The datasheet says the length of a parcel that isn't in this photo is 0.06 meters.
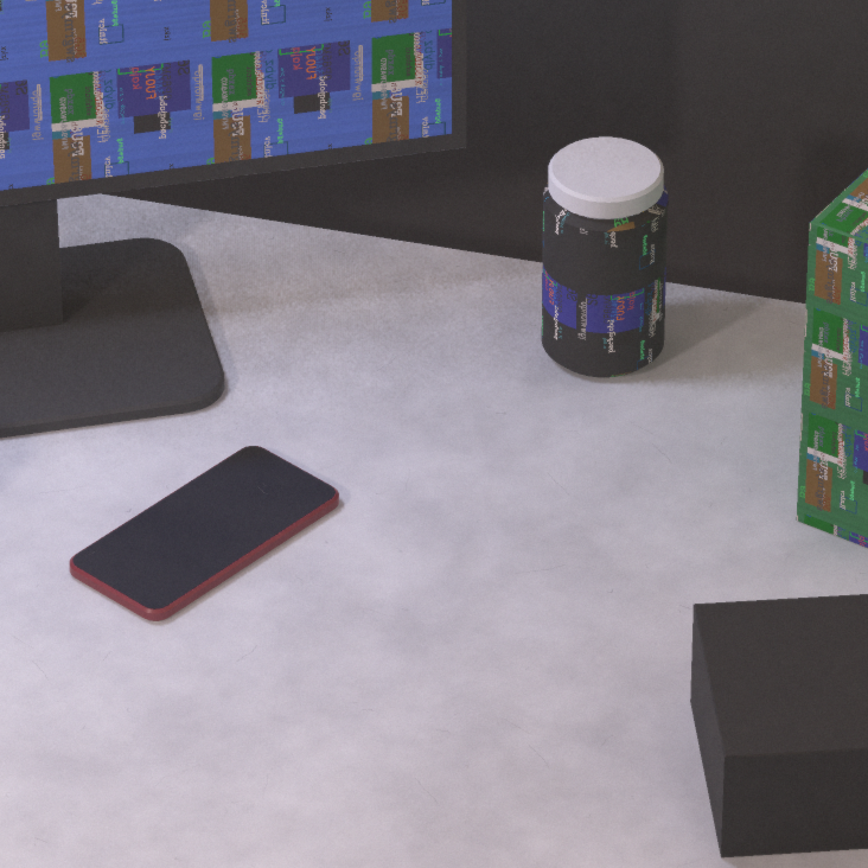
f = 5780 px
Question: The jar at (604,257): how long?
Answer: 0.14 meters

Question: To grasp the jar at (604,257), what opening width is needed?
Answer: 0.07 meters

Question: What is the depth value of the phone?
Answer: 3.21 meters

